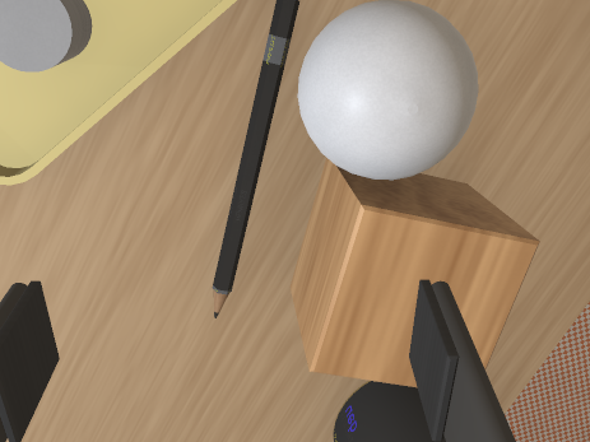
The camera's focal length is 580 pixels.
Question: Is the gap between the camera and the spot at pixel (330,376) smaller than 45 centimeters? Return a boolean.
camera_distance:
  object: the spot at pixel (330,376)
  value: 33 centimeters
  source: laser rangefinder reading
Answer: True

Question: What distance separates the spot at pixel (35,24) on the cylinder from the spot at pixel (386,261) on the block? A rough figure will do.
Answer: 16 centimeters

